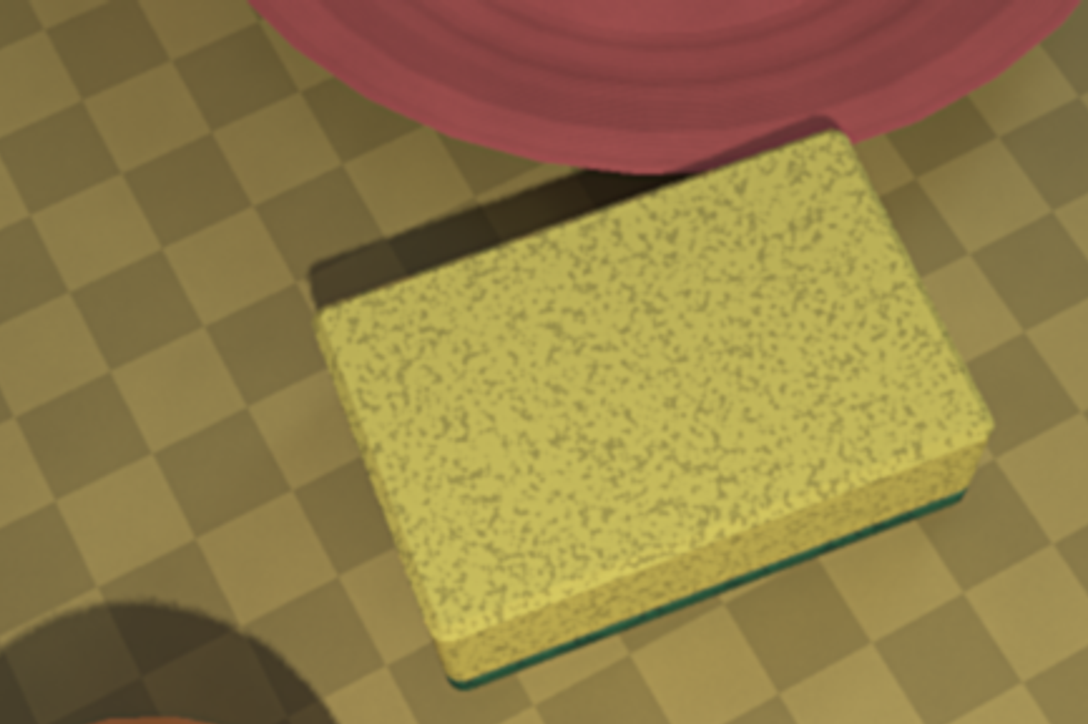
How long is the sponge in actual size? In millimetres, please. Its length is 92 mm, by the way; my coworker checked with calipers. 92 mm.
